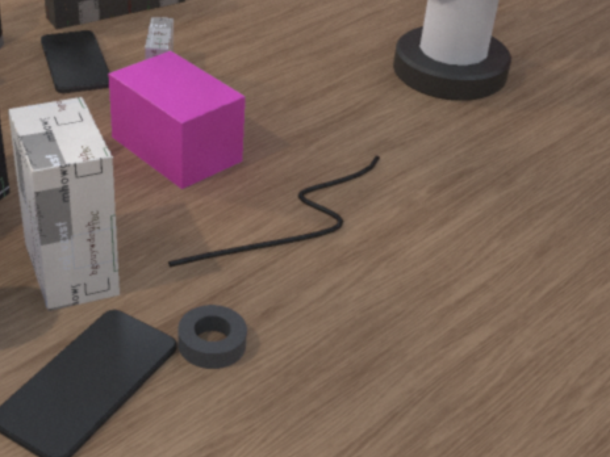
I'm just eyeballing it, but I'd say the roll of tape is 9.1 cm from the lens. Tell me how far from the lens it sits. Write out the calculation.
True span ≈ 5.8 cm
Edges: (178, 336), (246, 336)
Span in the image = 246 - 178 = 68 px
Focal length ≈ 970 px
Distance = focal length · true span / span in the image = 970 · 5.8 / 68 = 82.7 cm
